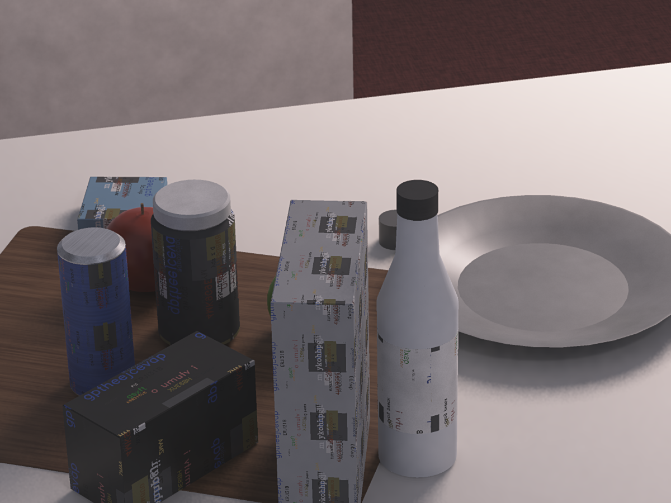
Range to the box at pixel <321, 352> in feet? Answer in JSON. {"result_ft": 5}
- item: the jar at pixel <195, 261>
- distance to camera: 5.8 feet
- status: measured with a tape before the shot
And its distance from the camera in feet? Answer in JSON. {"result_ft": 5.8}
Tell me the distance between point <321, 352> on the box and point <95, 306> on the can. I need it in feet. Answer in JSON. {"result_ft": 0.8}
